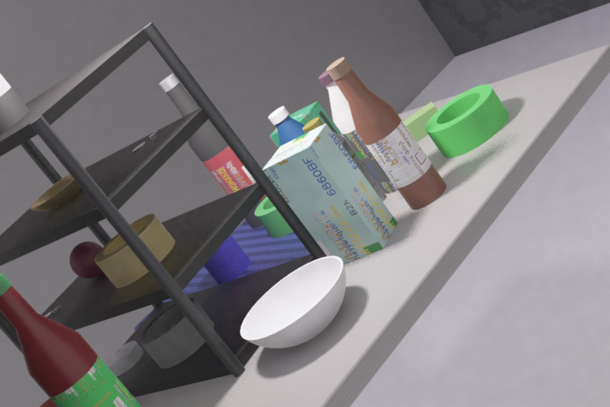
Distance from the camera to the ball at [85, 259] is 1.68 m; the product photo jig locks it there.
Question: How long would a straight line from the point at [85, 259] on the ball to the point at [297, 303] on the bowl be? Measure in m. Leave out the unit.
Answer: 0.38

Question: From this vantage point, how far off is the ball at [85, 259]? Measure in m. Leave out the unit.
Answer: 1.68

